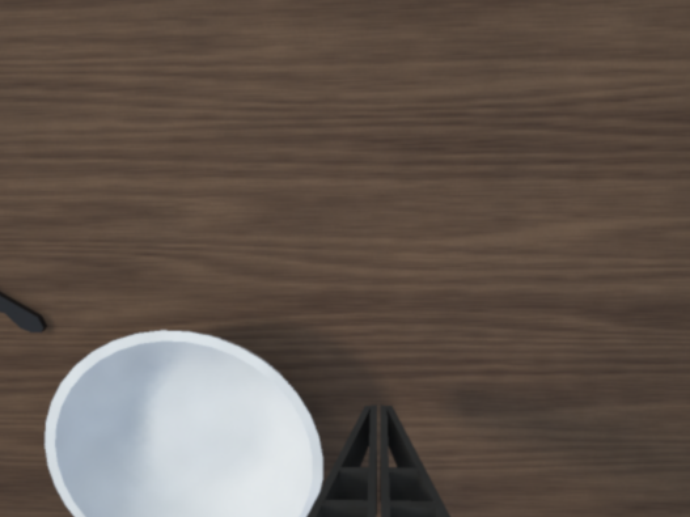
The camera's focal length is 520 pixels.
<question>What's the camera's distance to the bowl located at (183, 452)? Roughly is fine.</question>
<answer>It's 7 inches away.</answer>
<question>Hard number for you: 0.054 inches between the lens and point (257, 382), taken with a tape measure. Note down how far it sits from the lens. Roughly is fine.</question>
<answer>About 6 inches, going by the photo. Is 0.054 inches a typo?</answer>
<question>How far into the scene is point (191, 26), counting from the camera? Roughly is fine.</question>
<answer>About 6 inches from the camera.</answer>
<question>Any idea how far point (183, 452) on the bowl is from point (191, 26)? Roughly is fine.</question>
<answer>Straight line: 5 inches.</answer>
